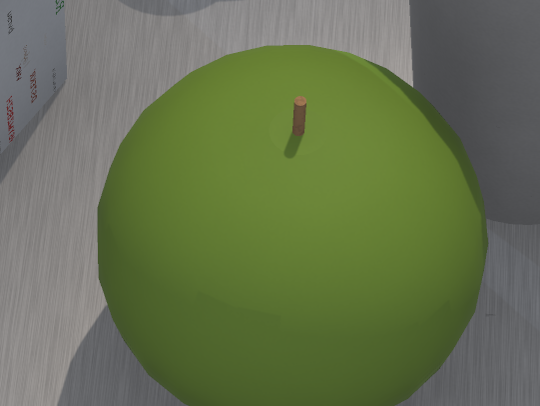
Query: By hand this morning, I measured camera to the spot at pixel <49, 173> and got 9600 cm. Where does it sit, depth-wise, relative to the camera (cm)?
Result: I think there's been a mix-up: it looks like 69.6 cm, not 9600 cm.
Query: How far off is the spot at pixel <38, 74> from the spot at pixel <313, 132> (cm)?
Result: 10.9 cm
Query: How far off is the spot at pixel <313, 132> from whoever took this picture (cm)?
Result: 60.8 cm
